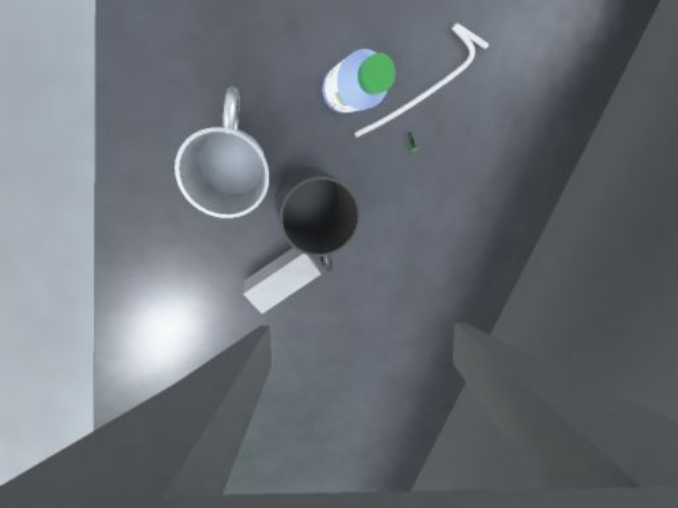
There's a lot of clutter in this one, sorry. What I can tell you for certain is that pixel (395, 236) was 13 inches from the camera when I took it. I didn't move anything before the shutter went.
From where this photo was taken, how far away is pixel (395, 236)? 13 inches
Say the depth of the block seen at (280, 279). roughly 11.2 inches
